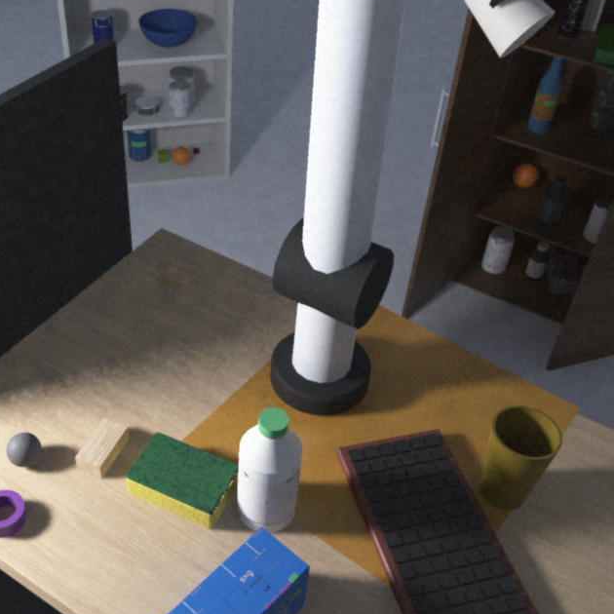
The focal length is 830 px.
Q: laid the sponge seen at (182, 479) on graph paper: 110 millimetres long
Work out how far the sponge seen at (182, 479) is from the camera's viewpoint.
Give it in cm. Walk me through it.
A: True size ≈ 11.0 cm, as given
Edges: (138, 459), (228, 499)
Size in pixels = √((228 − 138)² + (499 − 459)²) = 98 px
Depth = focal length × true size ÷ size in pixels = 830 × 11.0 ÷ 98 = 93.2 cm
